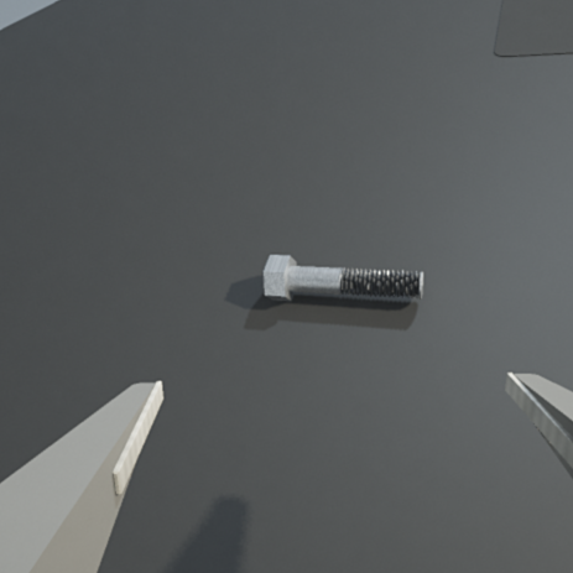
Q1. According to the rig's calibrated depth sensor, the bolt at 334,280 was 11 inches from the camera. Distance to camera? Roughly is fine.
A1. 11 inches.

